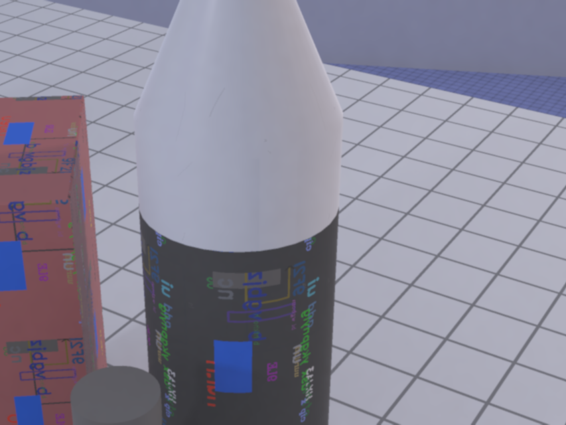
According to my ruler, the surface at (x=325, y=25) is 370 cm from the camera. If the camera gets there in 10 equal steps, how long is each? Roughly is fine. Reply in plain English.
It works out to 37 cm.
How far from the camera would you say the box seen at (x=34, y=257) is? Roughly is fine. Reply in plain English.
41 cm.
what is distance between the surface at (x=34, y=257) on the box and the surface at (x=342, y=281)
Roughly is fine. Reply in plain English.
I get 30 cm.
